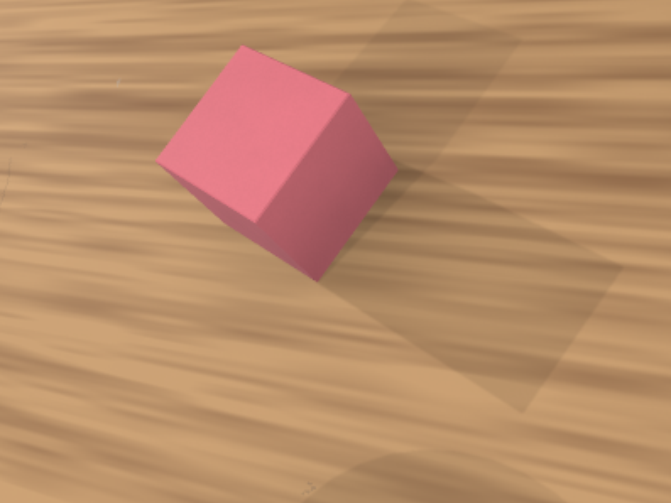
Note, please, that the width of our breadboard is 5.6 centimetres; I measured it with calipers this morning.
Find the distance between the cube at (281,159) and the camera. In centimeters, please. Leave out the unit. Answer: 21.4
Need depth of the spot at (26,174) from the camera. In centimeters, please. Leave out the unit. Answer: 30.9
